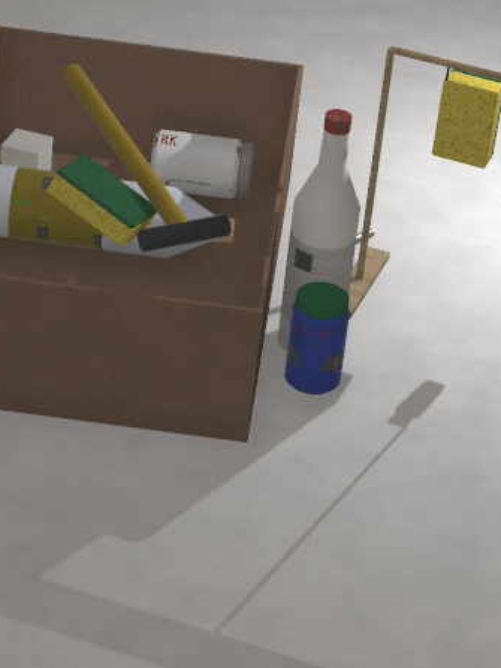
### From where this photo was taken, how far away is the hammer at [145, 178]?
Relative to the camera, the hammer at [145, 178] sits at a depth of 2.83 m.

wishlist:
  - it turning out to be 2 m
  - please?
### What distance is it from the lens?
The hammer at [145, 178] sits 2.83 m from the camera.

